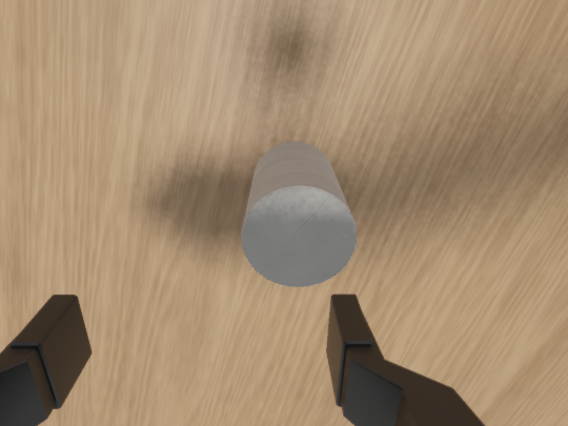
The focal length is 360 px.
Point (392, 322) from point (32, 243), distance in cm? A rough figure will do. ~26 cm
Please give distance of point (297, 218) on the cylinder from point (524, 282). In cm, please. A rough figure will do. ~20 cm
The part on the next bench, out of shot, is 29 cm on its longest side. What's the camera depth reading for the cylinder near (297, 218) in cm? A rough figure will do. ~15 cm
